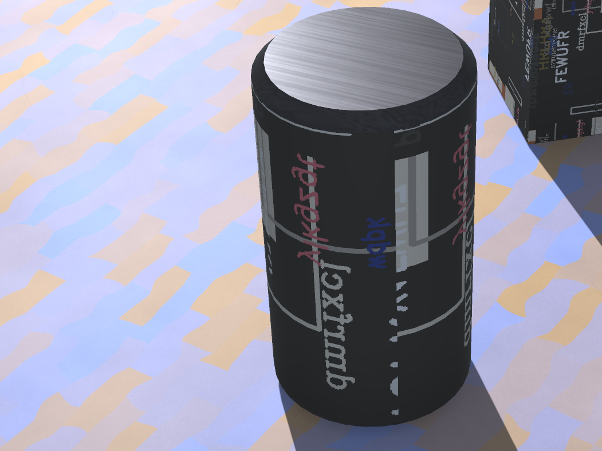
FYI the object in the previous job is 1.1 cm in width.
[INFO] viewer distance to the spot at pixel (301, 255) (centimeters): 45.9
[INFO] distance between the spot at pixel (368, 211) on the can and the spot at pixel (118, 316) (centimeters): 14.2
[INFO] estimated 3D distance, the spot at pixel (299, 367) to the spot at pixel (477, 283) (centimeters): 9.3
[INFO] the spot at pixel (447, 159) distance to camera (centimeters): 44
